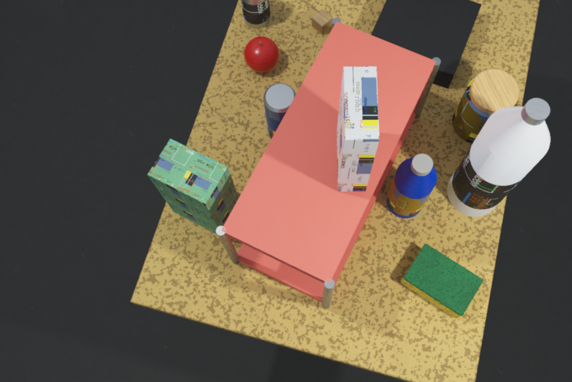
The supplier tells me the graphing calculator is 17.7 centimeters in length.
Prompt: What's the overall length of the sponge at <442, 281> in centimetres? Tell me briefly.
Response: 10.6 centimeters end to end.

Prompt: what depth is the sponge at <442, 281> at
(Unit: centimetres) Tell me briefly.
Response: 95.1 centimeters from the camera.

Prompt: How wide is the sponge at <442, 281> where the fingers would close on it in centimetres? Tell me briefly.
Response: Somewhere near 7.4 centimeters.

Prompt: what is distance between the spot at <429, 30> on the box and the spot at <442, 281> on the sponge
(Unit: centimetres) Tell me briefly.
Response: Roughly 45.2 centimeters.

